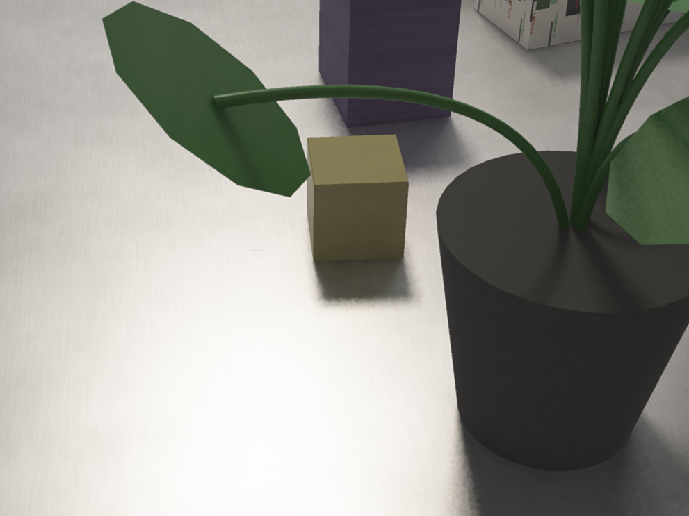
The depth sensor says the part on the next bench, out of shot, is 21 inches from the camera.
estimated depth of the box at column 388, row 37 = 24.2 inches
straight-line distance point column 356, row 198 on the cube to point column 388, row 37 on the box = 5.4 inches
